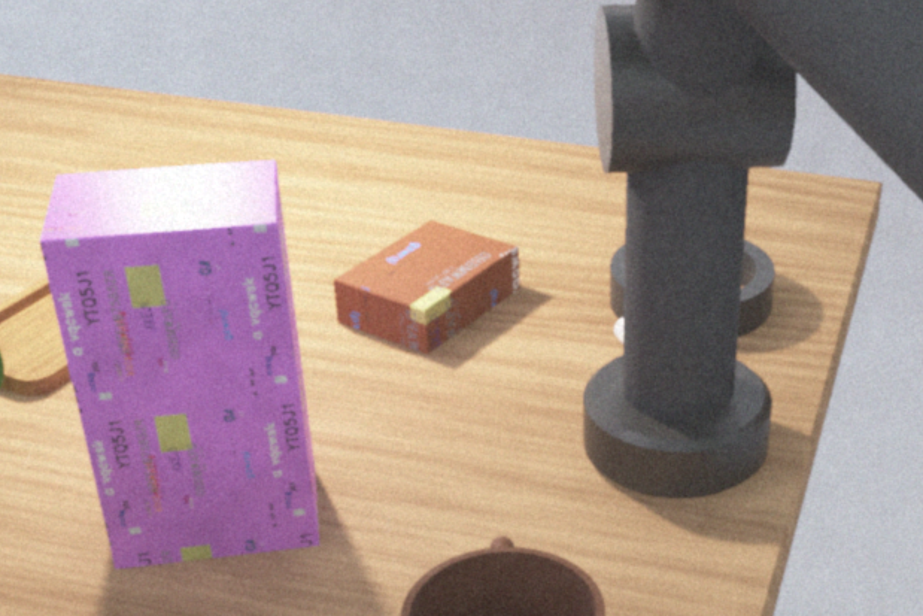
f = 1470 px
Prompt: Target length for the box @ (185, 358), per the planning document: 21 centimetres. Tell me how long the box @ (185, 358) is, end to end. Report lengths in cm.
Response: about 17.7 centimeters

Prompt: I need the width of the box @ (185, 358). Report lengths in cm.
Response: about 9.4 centimeters

